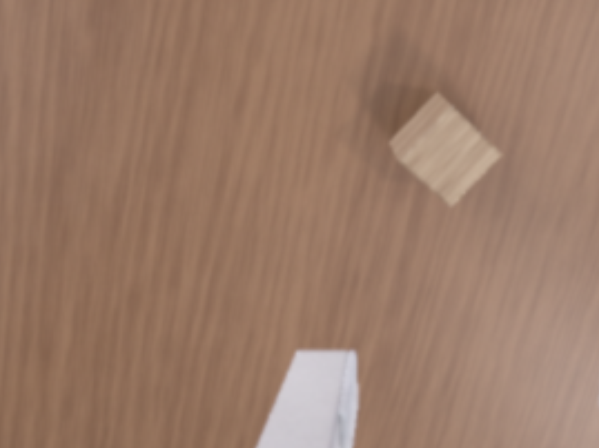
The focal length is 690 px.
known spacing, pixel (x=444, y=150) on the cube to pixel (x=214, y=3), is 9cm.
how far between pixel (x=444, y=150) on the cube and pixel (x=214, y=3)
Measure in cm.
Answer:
That's given as 9cm.
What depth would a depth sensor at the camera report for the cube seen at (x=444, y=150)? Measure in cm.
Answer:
That's 22cm.
